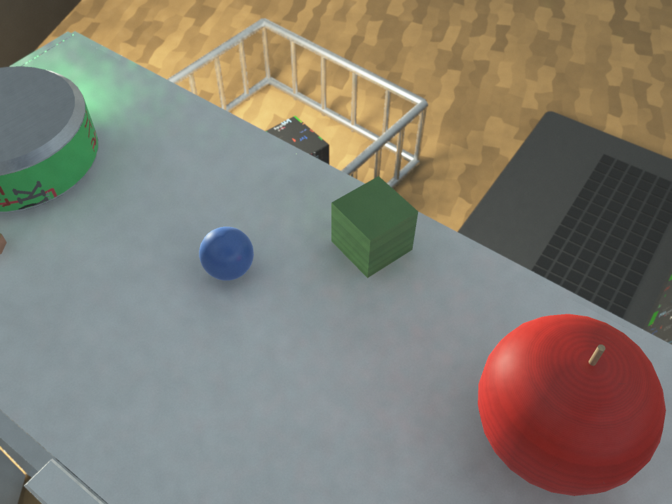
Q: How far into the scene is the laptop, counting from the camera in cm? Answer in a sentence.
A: It's roughly 84.7 cm from the lens.
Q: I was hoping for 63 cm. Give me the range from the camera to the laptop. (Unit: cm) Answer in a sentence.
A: That's 84.7 cm.
